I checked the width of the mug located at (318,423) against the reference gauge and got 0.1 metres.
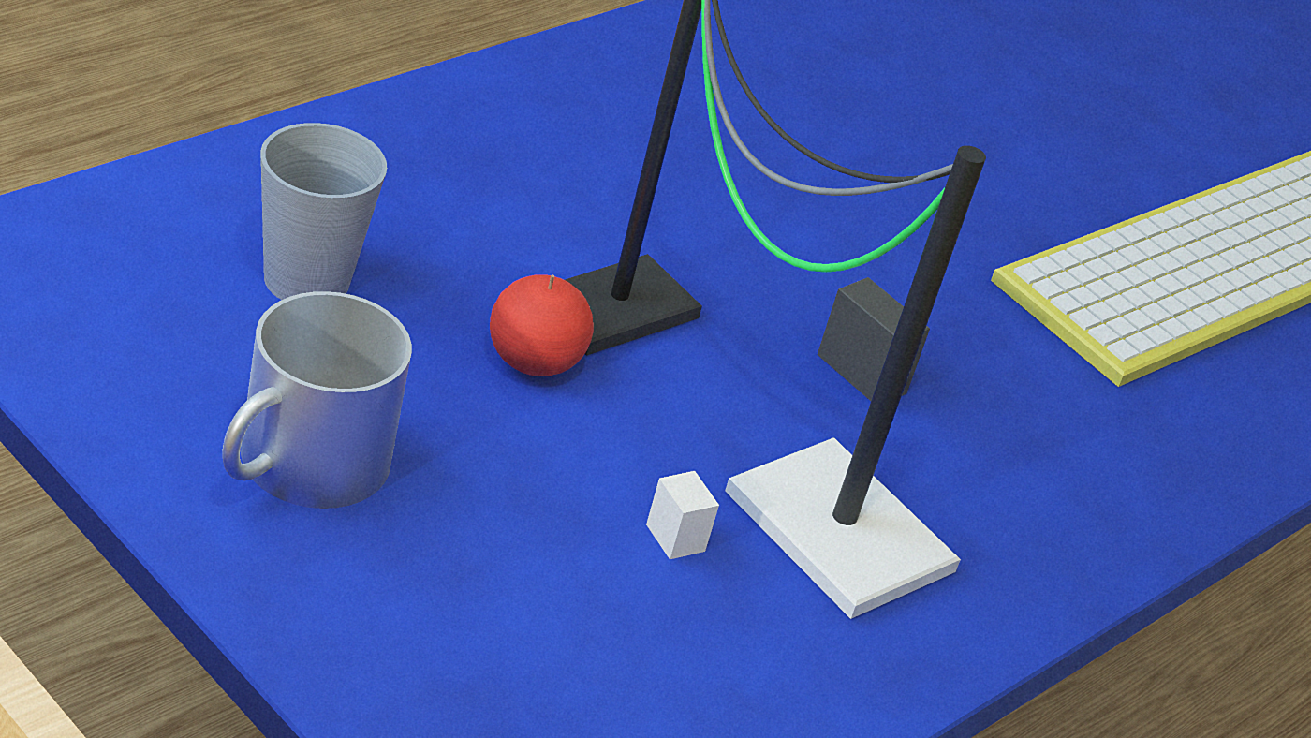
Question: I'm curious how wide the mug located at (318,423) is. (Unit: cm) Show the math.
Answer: True span = 10.0 cm, as given
So the width is 10.0 cm.
